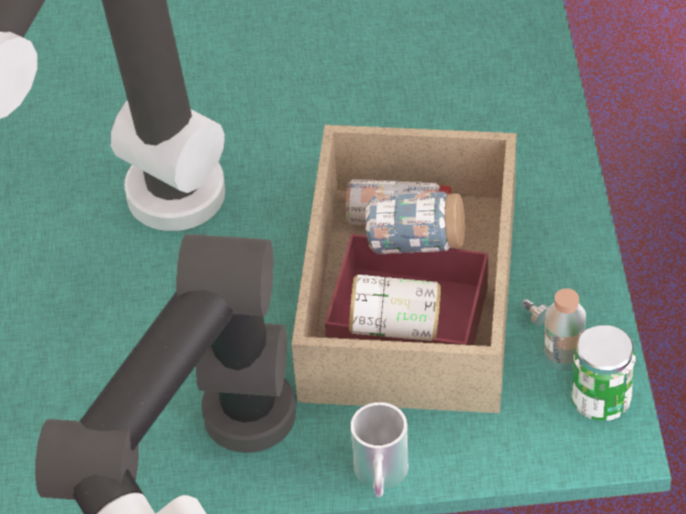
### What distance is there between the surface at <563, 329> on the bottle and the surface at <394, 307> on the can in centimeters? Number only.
22

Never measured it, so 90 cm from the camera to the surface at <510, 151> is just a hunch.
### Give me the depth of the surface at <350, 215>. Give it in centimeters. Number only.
288

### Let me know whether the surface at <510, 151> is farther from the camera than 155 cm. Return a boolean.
True

